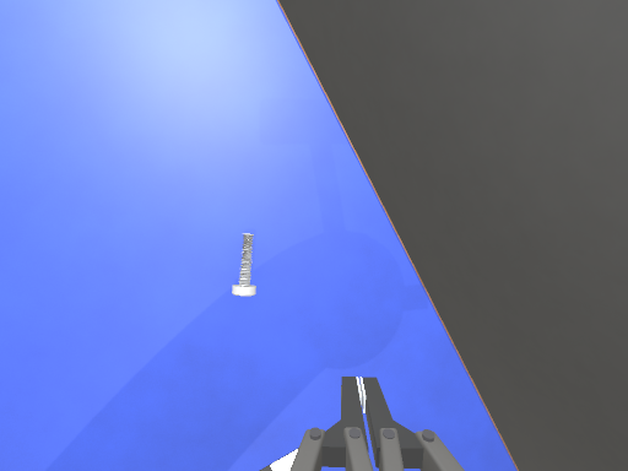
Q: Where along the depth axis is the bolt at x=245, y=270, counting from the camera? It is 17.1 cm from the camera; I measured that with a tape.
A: No need to estimate: it's 17.1 cm.
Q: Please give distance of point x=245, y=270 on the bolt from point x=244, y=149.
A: Straight line: 6.9 cm.
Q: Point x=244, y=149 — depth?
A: Depth: 18.2 cm.
